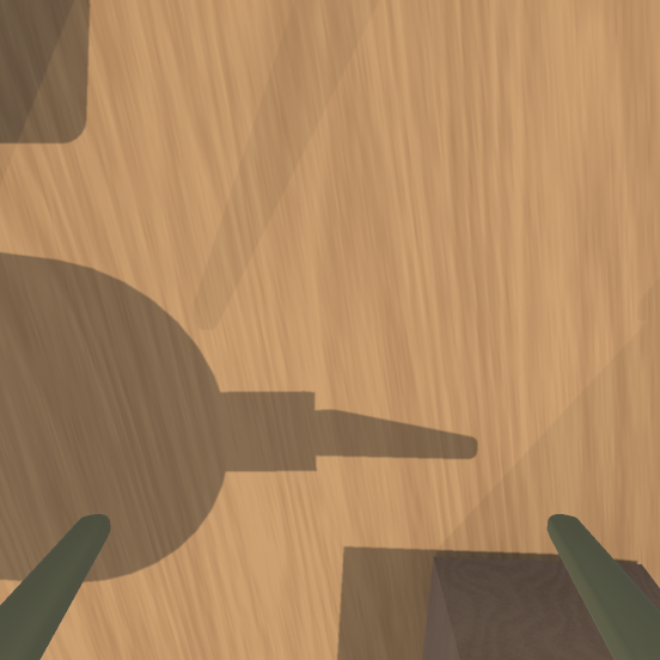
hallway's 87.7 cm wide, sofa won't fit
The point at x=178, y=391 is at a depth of 14.8 cm.
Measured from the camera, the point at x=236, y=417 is 15 cm away.
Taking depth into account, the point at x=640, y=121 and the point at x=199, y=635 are 16.8 cm apart.
